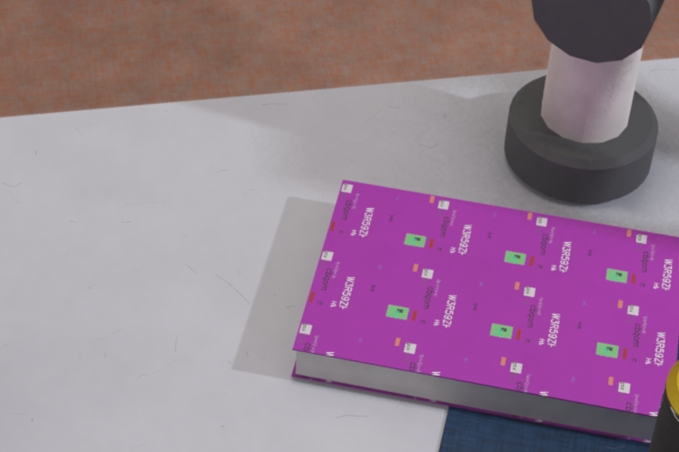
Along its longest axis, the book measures 198 millimetres.
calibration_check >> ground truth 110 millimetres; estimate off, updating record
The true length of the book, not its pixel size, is 110 millimetres.
